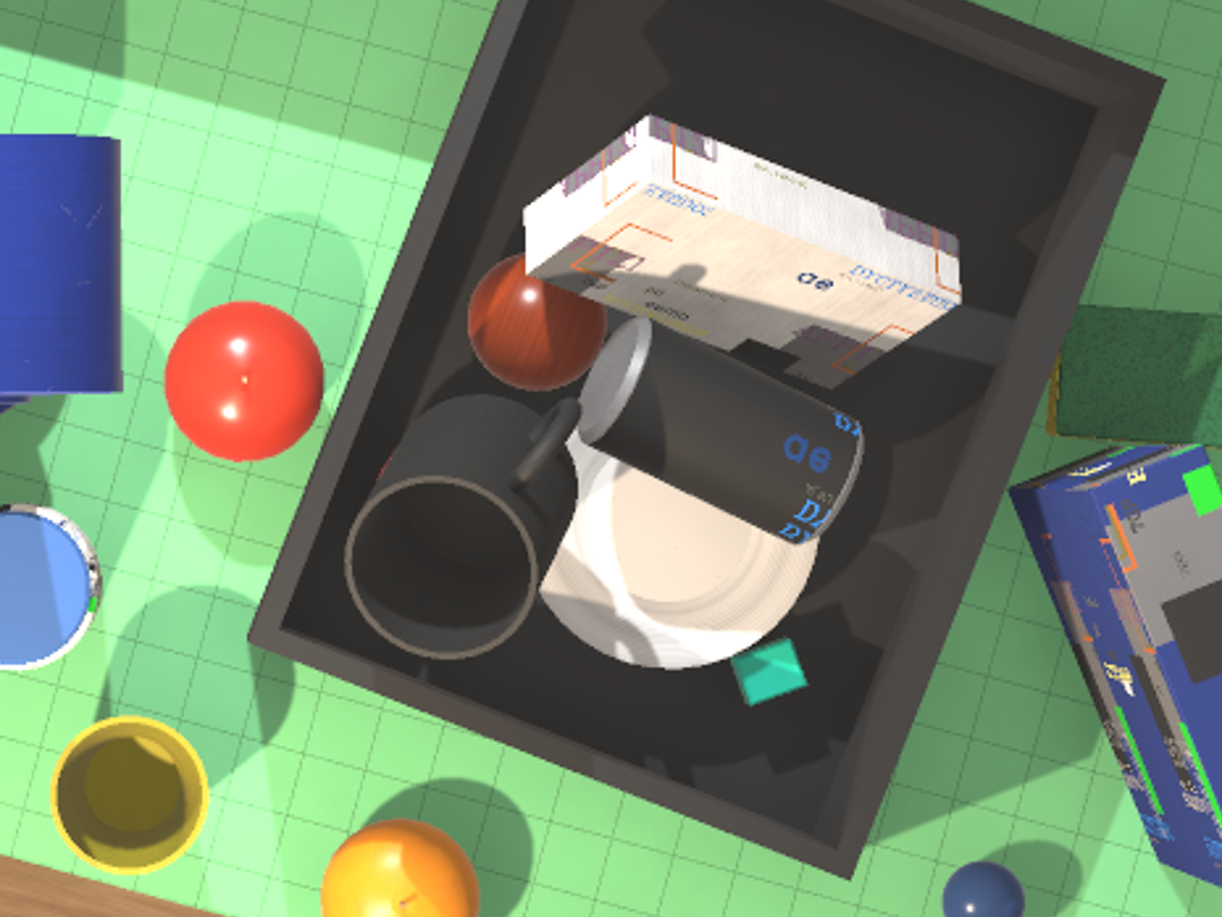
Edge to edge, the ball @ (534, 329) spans 0.2 ft.
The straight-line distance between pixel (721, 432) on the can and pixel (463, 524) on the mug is 0.4 ft.
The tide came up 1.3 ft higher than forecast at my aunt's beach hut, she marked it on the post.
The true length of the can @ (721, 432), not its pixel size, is 0.4 ft.
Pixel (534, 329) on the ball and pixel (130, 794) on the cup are 1 ft apart.
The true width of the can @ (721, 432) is 0.2 ft.
